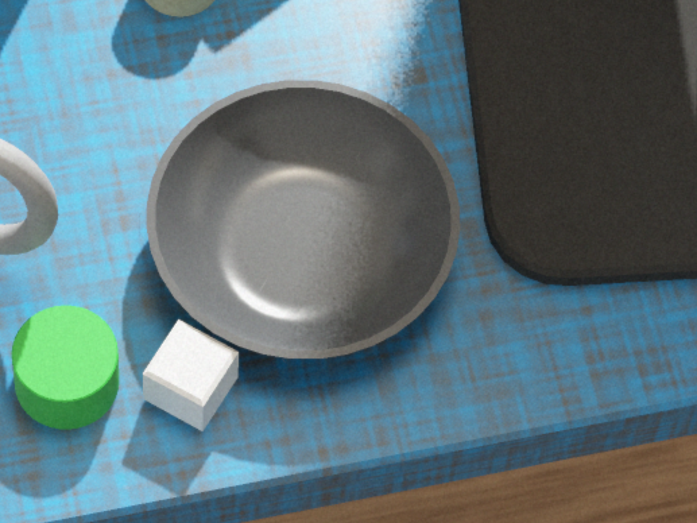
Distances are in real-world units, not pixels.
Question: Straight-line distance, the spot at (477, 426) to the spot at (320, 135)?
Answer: The direct distance between the spot at (477, 426) and the spot at (320, 135) works out to 11.5 centimeters.

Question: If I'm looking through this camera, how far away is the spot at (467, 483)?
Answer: The distance between the lens and the spot at (467, 483) is 173.8 centimeters.

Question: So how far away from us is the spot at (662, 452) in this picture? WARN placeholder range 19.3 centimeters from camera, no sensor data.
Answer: The spot at (662, 452) has a depth from the camera of 175.1 centimeters.

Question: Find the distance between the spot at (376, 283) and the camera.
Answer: The spot at (376, 283) has a depth from the camera of 111.3 centimeters.

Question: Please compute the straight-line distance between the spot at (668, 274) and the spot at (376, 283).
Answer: Measured in 3D, the distance from the spot at (668, 274) to the spot at (376, 283) is 9.7 centimeters.

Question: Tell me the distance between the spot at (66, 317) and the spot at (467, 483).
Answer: Taking depth into account, the spot at (66, 317) and the spot at (467, 483) are 68.1 centimeters apart.

